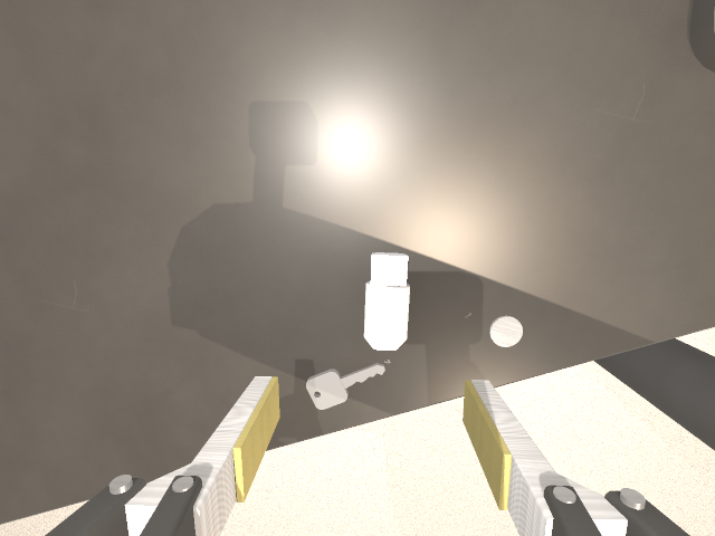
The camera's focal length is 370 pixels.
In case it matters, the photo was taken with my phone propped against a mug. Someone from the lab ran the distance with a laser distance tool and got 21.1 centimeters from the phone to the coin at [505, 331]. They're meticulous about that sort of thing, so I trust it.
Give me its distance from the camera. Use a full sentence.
The coin at [505, 331] sits 21.1 centimeters from the camera.
